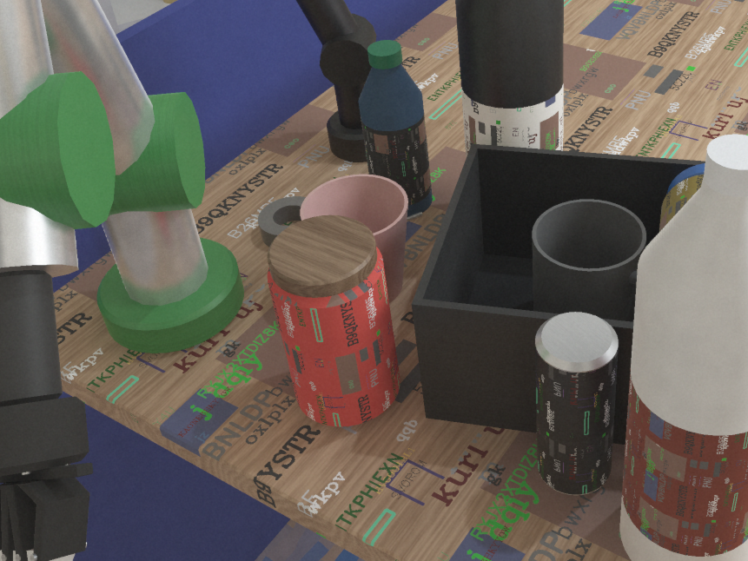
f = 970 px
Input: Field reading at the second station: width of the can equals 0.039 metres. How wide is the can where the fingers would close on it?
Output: 0.039 metres
